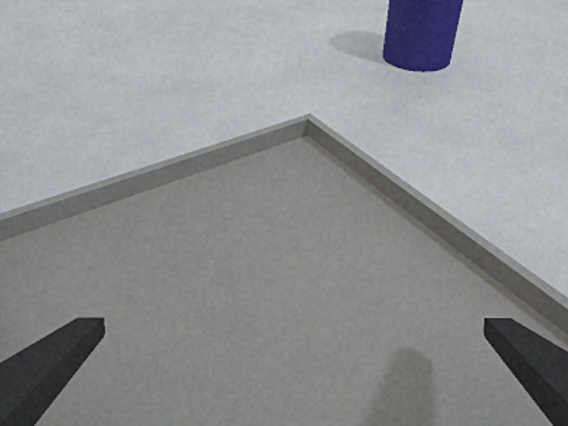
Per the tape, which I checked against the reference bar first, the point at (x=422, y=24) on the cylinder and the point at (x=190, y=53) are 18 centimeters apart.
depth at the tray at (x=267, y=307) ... 20.9 centimeters
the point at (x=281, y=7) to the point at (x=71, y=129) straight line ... 26.5 centimeters
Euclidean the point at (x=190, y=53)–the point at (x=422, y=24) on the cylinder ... 18 centimeters
